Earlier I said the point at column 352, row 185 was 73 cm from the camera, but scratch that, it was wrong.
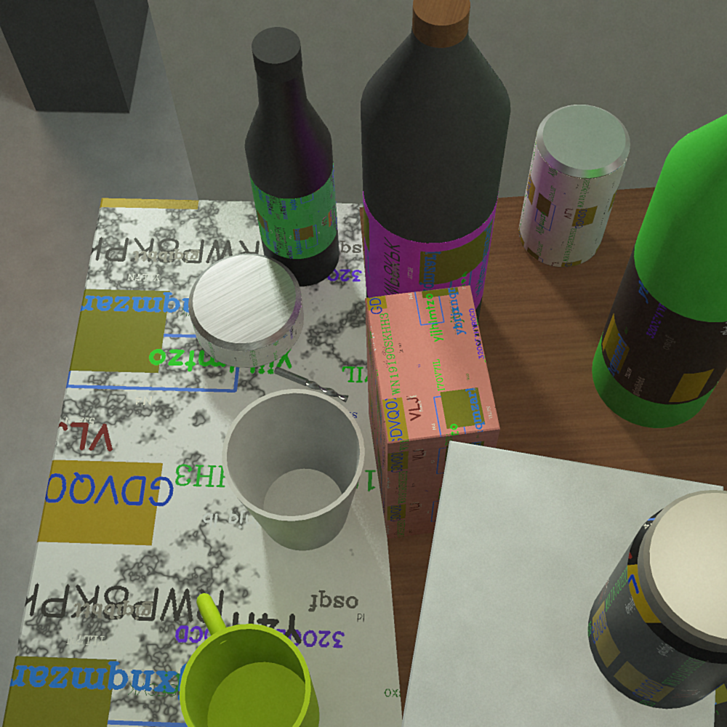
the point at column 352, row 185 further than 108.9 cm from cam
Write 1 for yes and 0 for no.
1
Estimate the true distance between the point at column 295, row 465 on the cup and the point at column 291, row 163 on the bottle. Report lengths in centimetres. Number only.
21.2
